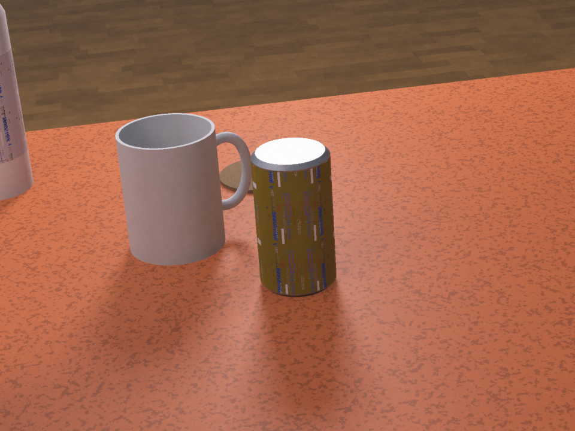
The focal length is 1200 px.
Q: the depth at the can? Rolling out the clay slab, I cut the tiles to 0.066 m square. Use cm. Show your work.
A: Real size ≈ 6.5 cm
Edges: (255, 219), (333, 215)
Size in the image = √((333 − 255)² + (219 − 215)²) = 78 px
Distance from the camera = focal length × real size / size in the image = 1200 × 6.5 / 78 = 100.0 cm
